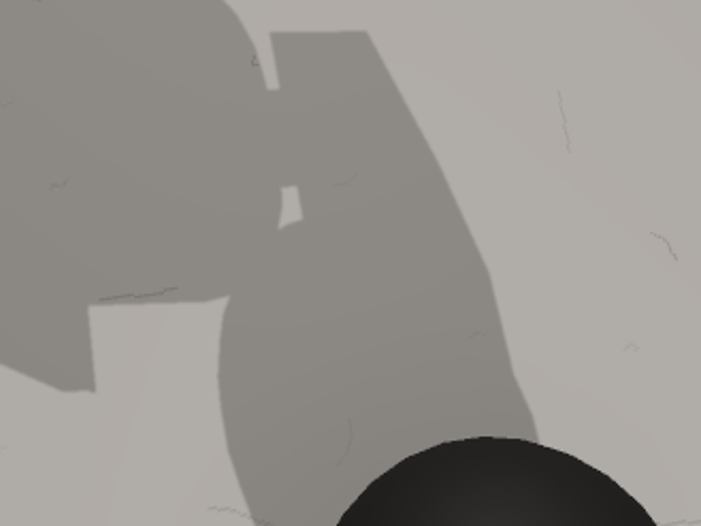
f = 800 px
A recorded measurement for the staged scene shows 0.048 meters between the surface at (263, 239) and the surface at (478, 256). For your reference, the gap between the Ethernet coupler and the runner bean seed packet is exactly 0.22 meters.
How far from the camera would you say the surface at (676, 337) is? 0.174 meters
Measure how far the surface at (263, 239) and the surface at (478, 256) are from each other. 0.048 meters
